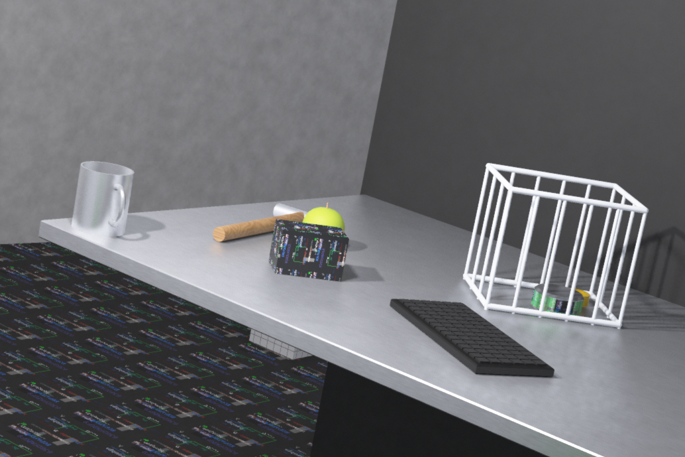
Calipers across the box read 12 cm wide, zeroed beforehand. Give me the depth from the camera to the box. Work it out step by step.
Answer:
Actual span ≈ 12.0 cm (as stated)
Opposite edges: (271, 245), (345, 255)
Apparent span = √((345 − 271)² + (255 − 245)²) = 75 px
Focal length ≈ 1670 px
Distance = focal length × actual span / apparent span = 1670 × 12.0 / 75 = 267.2 cm
